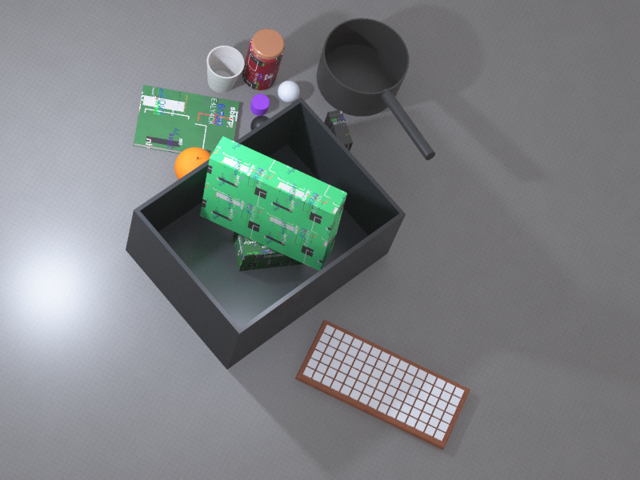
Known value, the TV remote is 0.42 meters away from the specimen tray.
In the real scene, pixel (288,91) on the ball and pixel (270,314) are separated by 0.54 meters, point to point.
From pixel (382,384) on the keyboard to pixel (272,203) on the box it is 0.4 meters.
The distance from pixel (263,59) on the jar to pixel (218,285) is 0.45 meters.
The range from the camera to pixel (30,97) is 4.09 meters.
